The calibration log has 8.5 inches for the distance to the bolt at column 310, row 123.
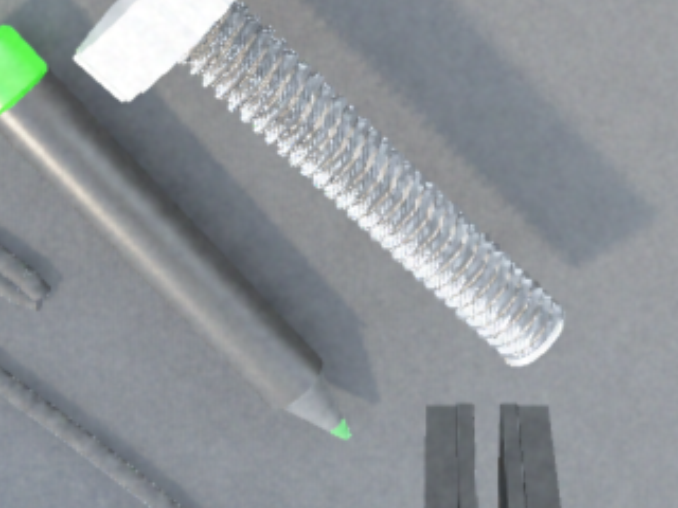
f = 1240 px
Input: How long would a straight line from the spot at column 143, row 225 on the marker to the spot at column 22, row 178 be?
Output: approx. 1.2 inches
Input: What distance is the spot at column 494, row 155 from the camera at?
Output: approx. 9.6 inches
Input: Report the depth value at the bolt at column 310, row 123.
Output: 8.5 inches
